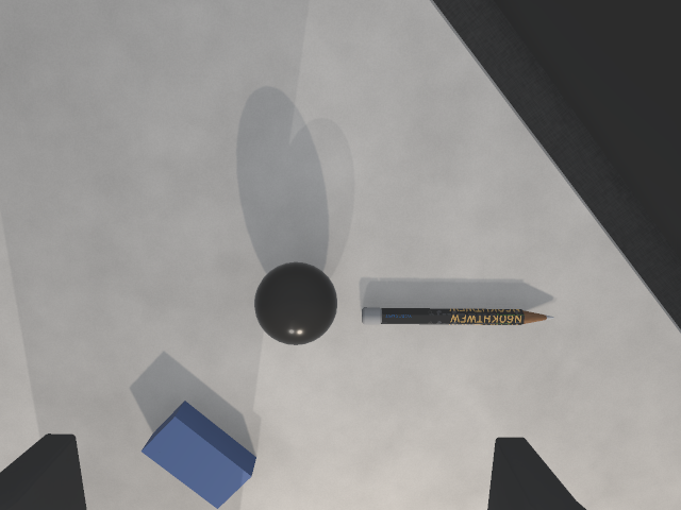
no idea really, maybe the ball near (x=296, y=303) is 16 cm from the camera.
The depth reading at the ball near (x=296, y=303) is 20.1 cm.
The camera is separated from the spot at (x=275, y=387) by 25.5 cm.
